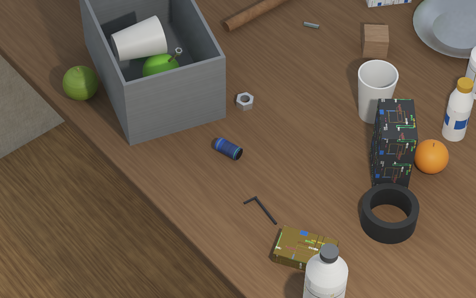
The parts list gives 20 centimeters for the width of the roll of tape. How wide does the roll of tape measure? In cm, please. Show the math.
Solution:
Real span = 20.0 cm (your figure)
There's nothing to calculate: the width is 20.0 cm.
